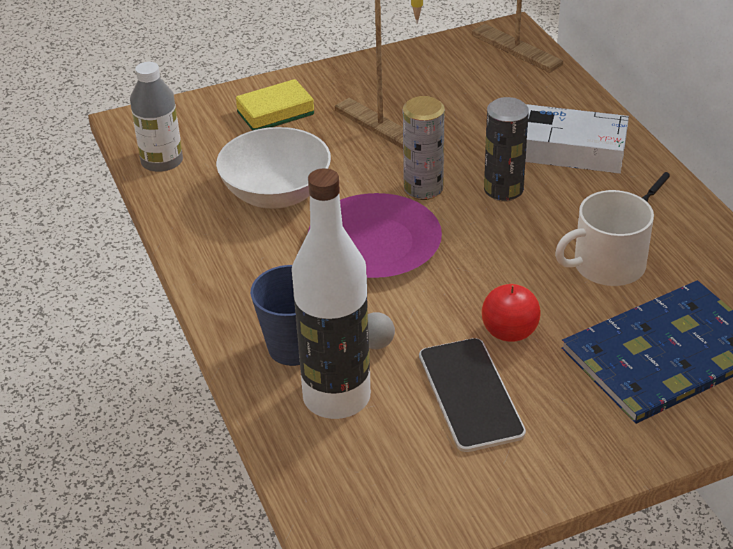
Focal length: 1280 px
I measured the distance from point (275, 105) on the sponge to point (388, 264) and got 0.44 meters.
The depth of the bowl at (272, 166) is 2.11 meters.
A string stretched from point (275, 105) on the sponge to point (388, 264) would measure 0.44 meters.
